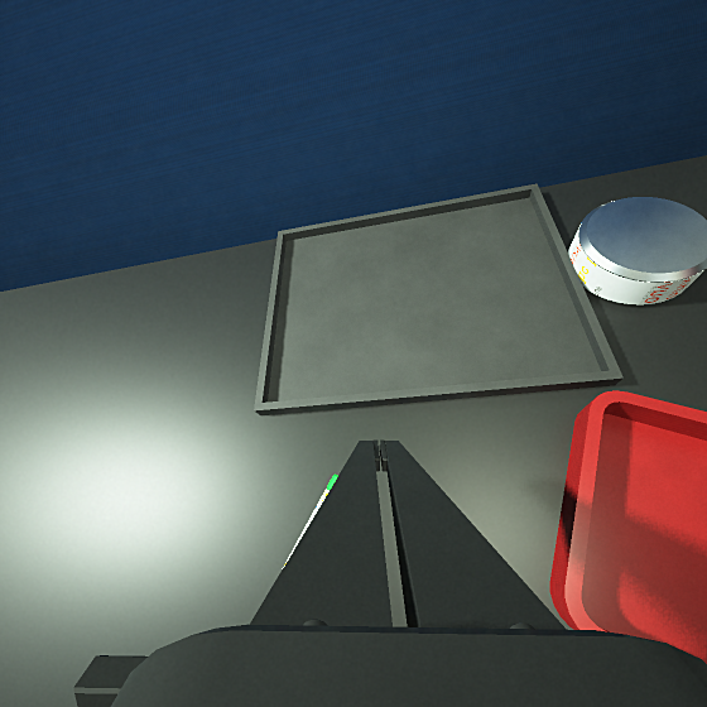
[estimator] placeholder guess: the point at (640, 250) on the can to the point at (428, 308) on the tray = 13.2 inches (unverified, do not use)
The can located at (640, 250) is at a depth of 9.4 inches.
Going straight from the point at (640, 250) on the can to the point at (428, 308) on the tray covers 6 inches.
